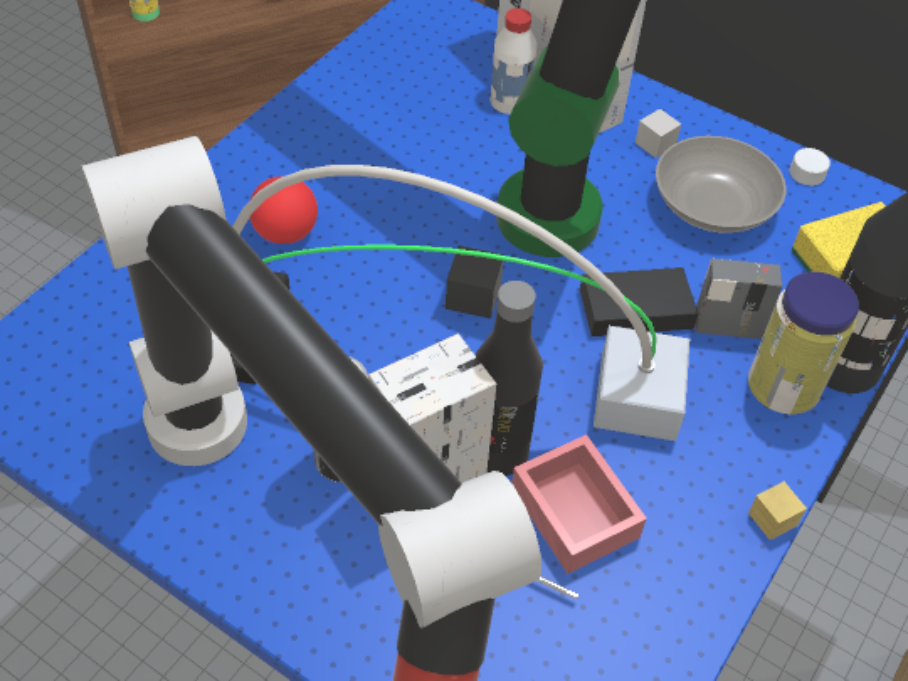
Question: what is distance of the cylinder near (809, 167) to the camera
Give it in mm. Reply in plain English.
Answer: The cylinder near (809, 167) sits 1343 millimeters from the camera.

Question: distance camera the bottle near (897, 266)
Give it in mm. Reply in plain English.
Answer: The camera sees the bottle near (897, 266) at a depth of 1025 millimeters.

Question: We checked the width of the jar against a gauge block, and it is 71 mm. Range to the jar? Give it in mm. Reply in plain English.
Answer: The camera sees the jar at a depth of 1063 millimeters.

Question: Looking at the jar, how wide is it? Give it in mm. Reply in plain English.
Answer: The true width of the jar is 71 millimeters.

